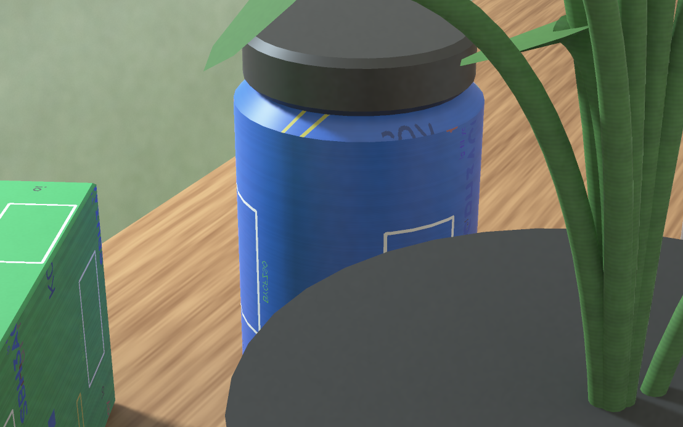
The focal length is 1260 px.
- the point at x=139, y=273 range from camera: 457 mm
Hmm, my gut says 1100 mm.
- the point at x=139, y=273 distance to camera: 457 mm
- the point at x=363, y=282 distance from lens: 226 mm
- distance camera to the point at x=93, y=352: 353 mm
